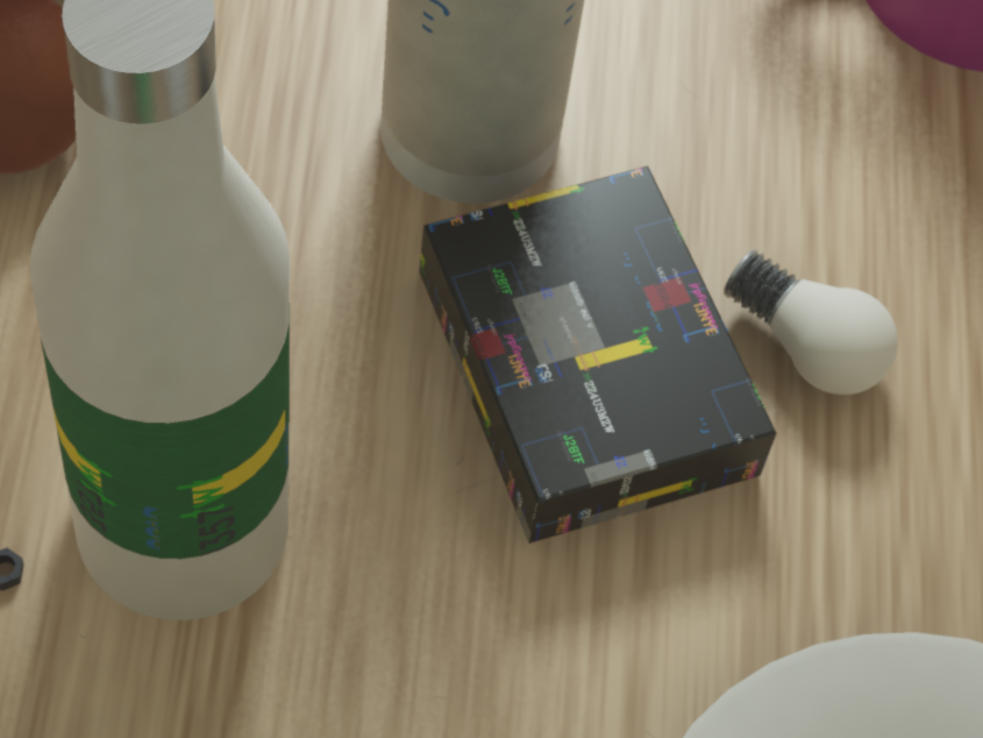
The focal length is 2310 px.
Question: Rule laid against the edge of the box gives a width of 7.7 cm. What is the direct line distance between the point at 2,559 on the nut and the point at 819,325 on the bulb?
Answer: 24.8 cm

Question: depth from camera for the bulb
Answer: 68.1 cm

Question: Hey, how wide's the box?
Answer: 7.7 cm

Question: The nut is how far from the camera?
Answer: 66.7 cm

